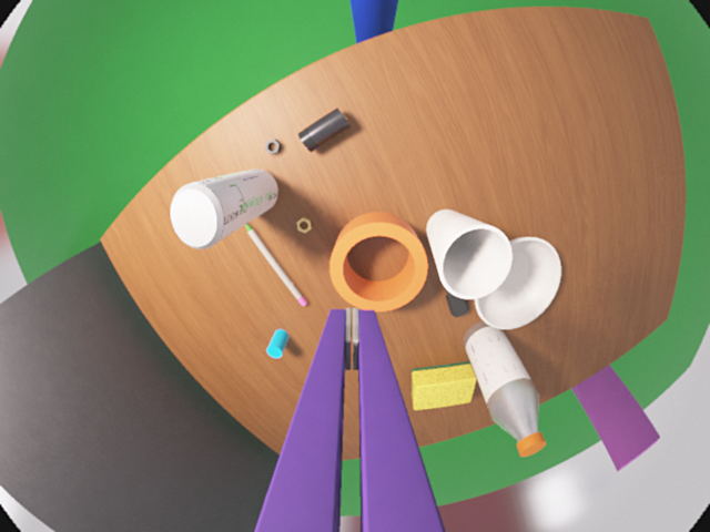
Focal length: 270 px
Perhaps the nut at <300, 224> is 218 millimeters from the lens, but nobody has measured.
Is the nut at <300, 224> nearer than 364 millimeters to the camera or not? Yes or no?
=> yes
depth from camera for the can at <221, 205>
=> approximately 172 millimeters
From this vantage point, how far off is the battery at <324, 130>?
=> approximately 241 millimeters
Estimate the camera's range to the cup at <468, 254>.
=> approximately 272 millimeters
